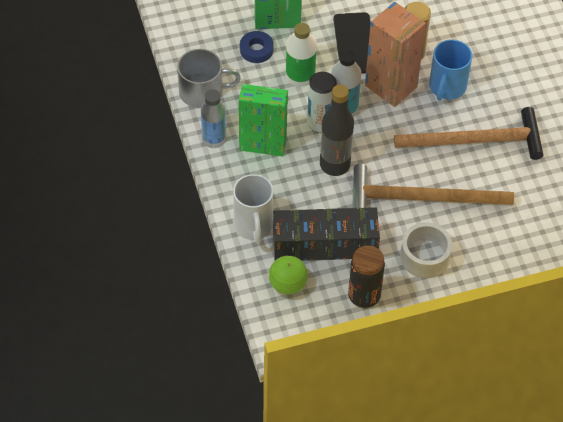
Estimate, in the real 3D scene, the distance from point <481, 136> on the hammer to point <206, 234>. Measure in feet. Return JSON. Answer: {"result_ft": 3.7}
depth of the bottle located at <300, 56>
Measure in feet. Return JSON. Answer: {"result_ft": 10.6}
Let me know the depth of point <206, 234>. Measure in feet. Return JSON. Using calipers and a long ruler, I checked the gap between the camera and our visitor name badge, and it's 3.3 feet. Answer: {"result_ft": 13.6}
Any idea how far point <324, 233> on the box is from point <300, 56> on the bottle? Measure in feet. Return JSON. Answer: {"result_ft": 1.3}
